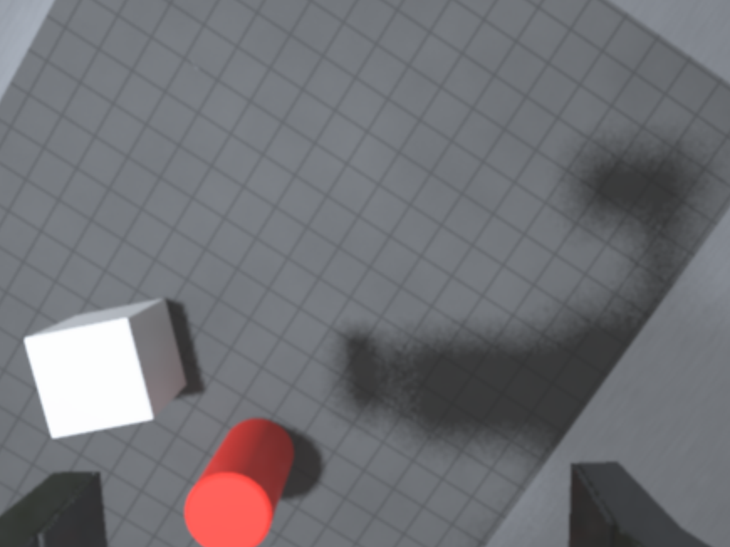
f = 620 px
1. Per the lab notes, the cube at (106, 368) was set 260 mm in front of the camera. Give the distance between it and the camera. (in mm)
260
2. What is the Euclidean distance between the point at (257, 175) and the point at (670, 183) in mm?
192
